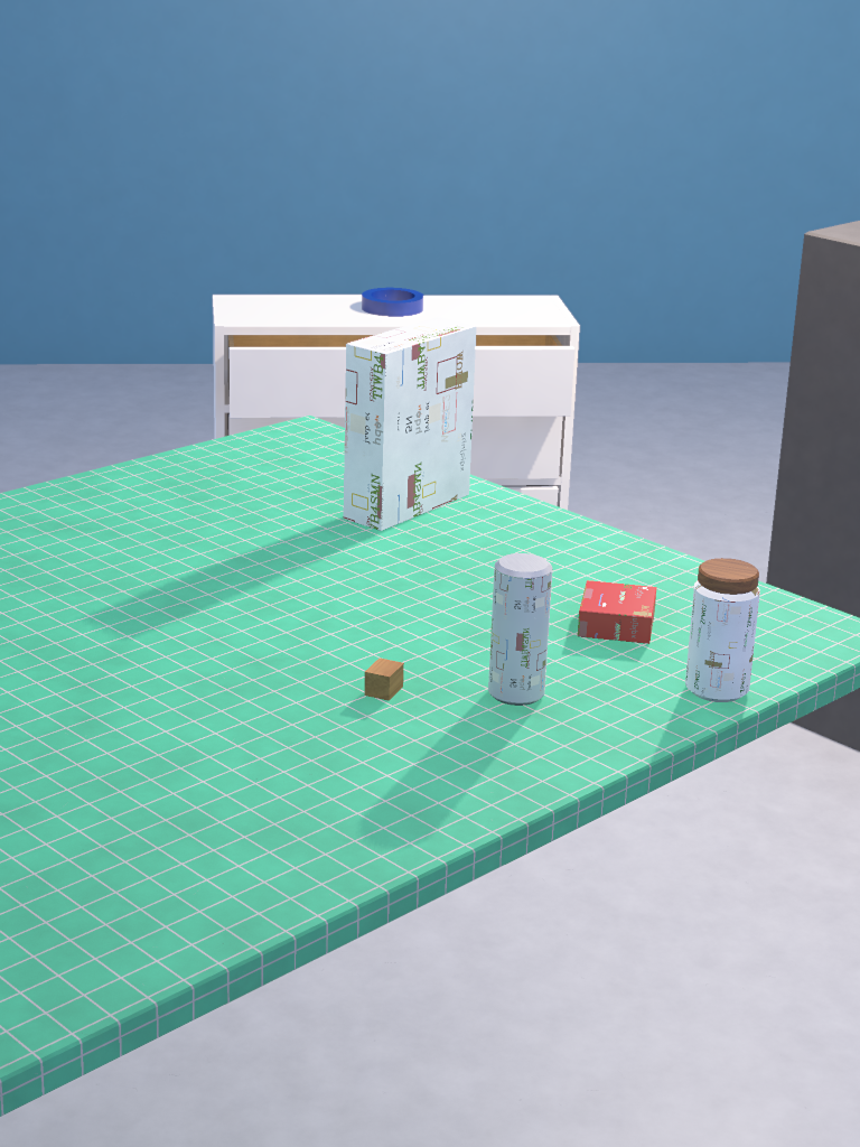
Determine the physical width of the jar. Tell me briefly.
0.06 meters, roughly.

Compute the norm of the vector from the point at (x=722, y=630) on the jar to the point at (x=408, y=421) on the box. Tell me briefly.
roughly 0.54 meters

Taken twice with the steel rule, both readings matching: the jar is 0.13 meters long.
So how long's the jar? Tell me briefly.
It's 0.13 meters.

